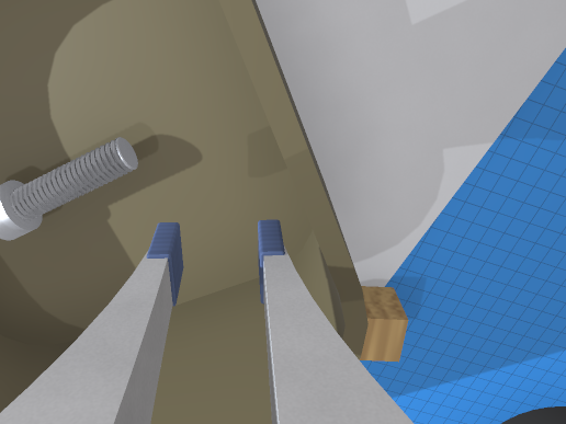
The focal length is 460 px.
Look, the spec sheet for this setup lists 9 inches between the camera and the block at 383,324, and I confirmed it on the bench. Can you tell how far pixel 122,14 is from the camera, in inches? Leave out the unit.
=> 7.1
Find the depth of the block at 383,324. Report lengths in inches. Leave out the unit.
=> 9
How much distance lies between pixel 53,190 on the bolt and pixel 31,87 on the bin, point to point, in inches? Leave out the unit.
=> 1.8
